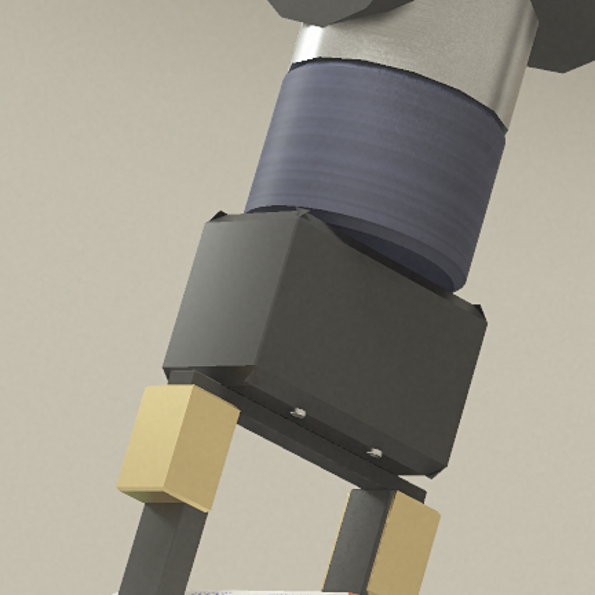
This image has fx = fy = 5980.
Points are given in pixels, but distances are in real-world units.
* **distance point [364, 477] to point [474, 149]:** 0.11 metres.
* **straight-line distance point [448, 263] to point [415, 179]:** 0.03 metres.
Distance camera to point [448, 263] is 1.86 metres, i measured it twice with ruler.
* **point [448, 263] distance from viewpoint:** 1.86 metres.
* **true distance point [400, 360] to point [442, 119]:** 0.08 metres.
